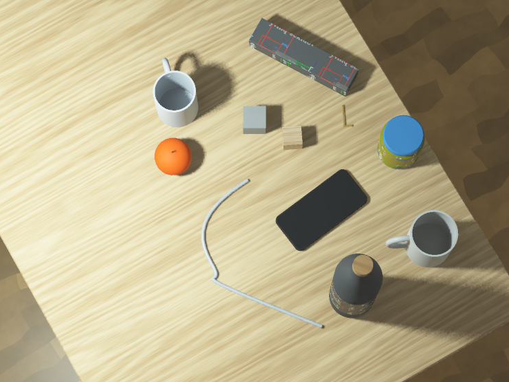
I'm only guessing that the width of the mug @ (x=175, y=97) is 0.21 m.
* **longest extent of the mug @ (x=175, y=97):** 0.11 m
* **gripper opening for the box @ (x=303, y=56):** 0.05 m
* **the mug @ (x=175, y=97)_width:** 0.07 m
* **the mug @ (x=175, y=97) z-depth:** 2.66 m
